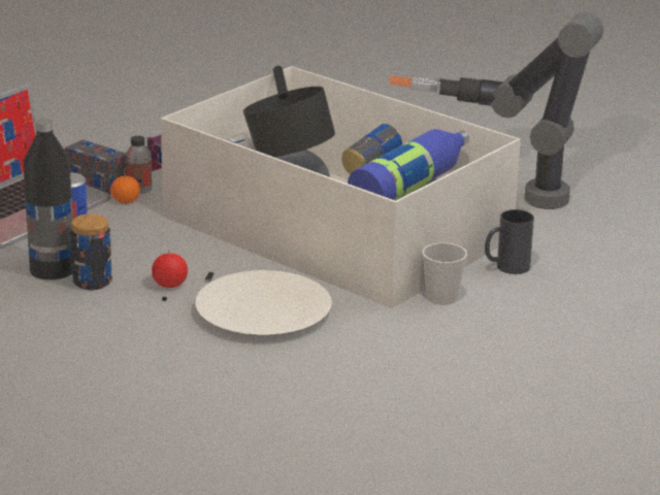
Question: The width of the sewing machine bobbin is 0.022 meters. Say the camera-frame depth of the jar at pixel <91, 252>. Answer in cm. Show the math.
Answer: Physical size: about 7.3 cm
Opposite edges: (71, 252), (110, 250)
Apparent size = sqrt((110 - 71)^2 + (252 - 250)^2) = 39 px
Focal length: about 1790 px
Distance = focal length * physical size / apparent size = 1790 * 7.3 / 39 = 335.1 cm
